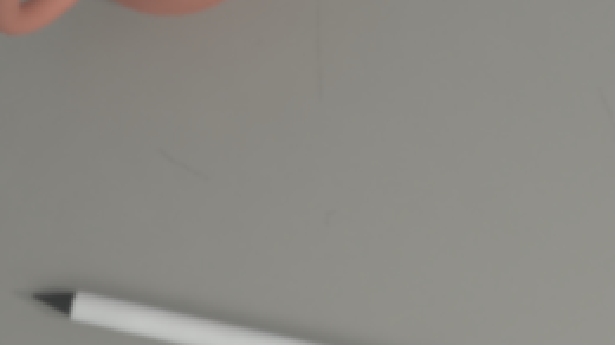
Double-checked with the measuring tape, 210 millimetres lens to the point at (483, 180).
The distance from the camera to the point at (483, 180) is 210 millimetres.
